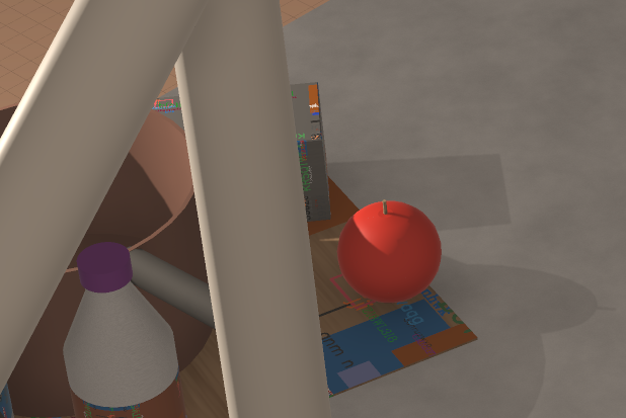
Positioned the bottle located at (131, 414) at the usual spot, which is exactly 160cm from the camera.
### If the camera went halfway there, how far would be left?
80cm

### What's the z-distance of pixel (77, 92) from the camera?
122.2cm

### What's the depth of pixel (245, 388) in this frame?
143cm

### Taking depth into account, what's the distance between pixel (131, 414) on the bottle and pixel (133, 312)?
6.6cm

